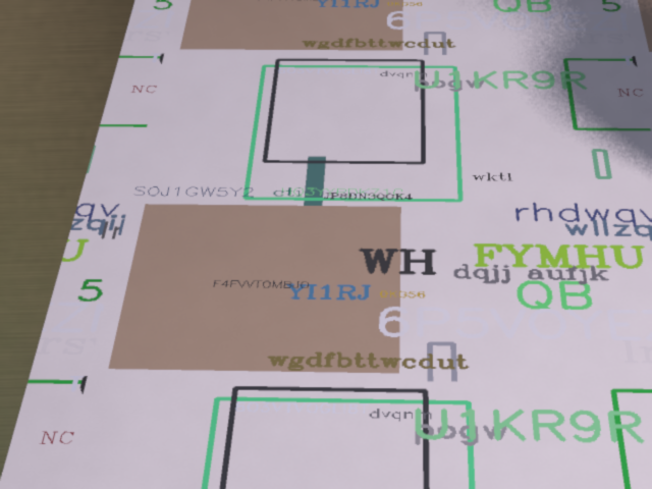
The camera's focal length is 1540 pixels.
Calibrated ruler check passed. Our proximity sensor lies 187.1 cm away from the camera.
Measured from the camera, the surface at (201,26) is 60.7 cm away.
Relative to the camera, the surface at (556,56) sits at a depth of 58.5 cm.
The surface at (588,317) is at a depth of 46.8 cm.
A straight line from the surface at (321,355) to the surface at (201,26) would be 19.7 cm long.
